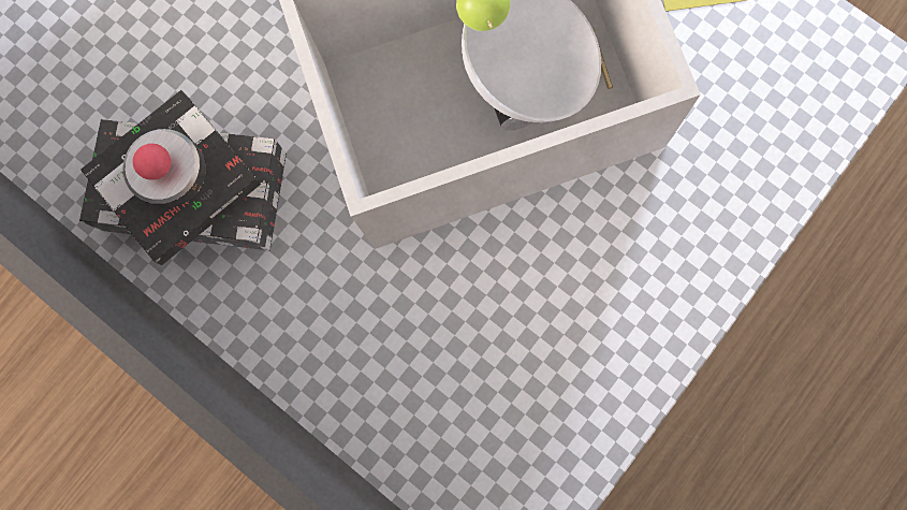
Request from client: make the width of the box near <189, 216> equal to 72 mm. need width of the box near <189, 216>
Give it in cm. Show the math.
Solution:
Depth ≈ 116.2 cm
Edge pixels: (119, 218), (221, 136)
Size in the image = √((221 - 119)² + (218 - 136)²) = 131 px
Focal length ≈ 1020 px
Actual size = depth · size in the image / focal length = 116.2 · 131 / 1020 = 14.9 cm
